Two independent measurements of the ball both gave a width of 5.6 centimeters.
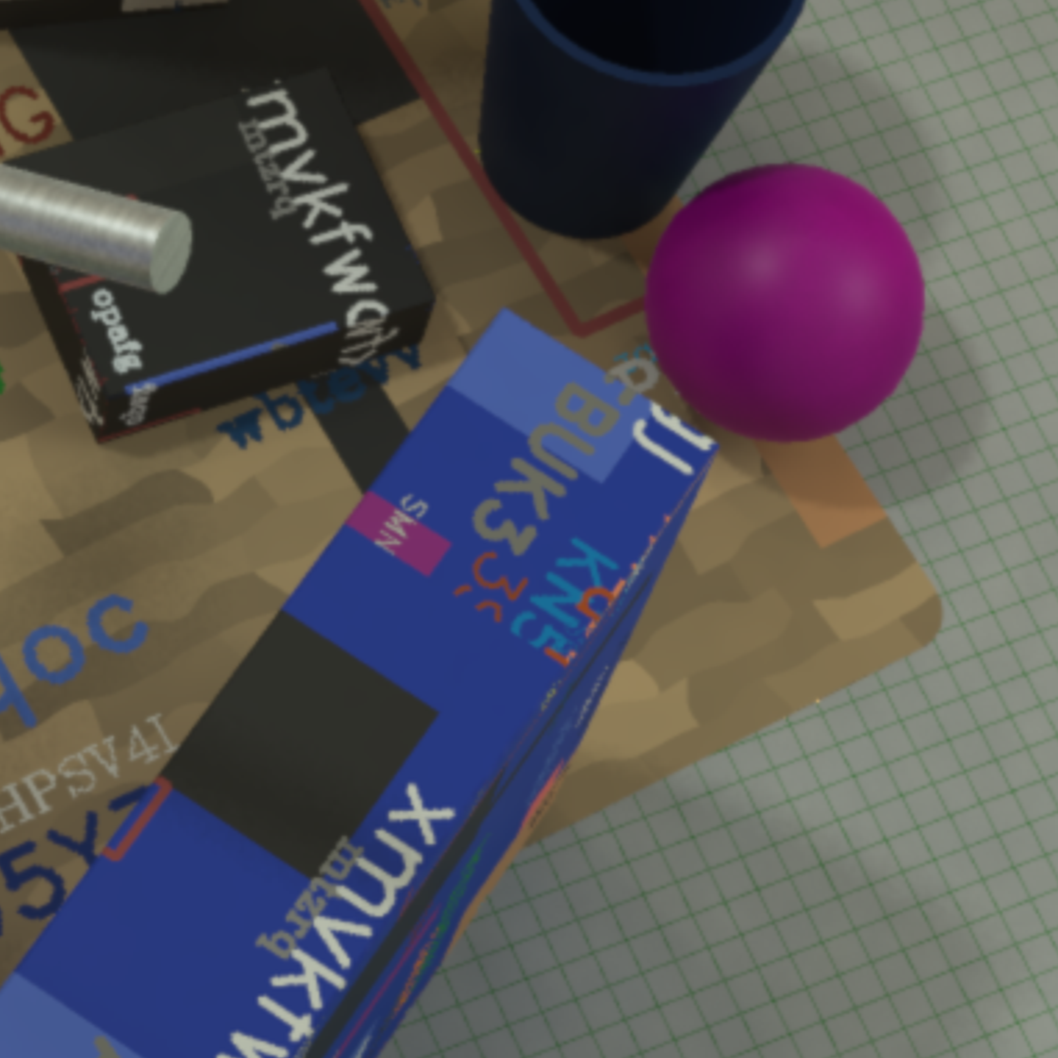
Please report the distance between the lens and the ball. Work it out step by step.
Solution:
Physical size = 5.6 cm (given)
Endpoints: (645, 302), (923, 302)
Size in the image = 923 - 645 = 278 px
Focal length: about 4930 px
Distance = focal length * physical size / size in the image = 4930 * 5.6 / 278 = 99.3 cm
